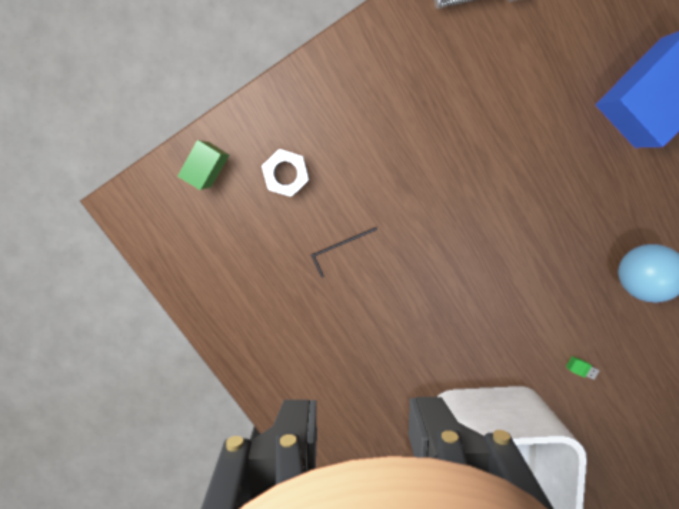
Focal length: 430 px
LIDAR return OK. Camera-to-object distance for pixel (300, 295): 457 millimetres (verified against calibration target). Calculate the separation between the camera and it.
The range from the camera to pixel (300, 295) is 457 millimetres.
